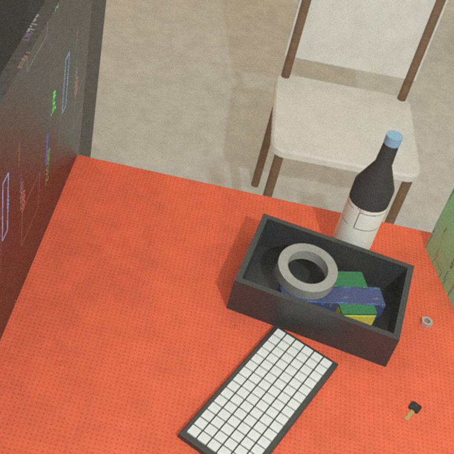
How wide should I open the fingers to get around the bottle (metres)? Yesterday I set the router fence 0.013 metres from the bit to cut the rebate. about 0.07 metres
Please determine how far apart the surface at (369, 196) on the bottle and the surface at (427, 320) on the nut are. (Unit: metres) about 0.26 metres
